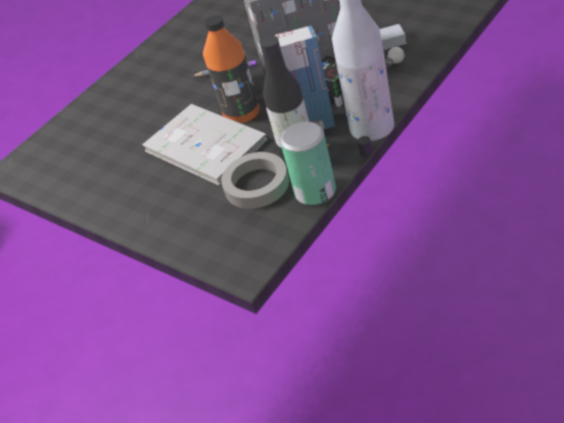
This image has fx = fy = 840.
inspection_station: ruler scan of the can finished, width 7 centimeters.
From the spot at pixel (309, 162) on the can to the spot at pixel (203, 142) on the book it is 31 centimeters.
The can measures 7 centimeters across.
